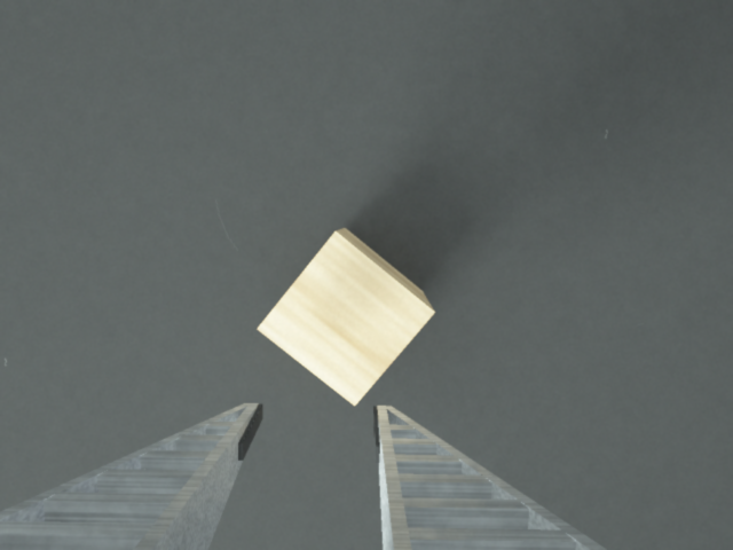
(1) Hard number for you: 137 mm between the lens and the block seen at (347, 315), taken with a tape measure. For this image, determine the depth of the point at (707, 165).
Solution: About 166 mm
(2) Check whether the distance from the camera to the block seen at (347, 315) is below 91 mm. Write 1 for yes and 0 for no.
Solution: 0
